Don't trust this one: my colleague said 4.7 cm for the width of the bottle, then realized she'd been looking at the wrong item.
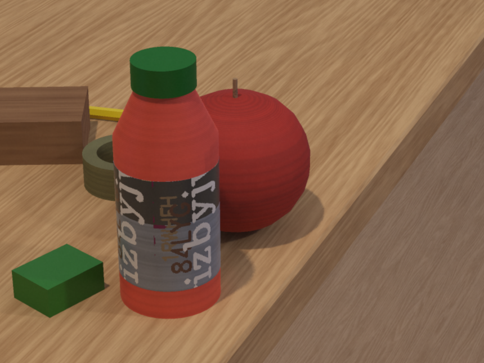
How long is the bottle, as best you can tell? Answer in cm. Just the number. 12.8
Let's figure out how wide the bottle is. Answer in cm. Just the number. 4.8
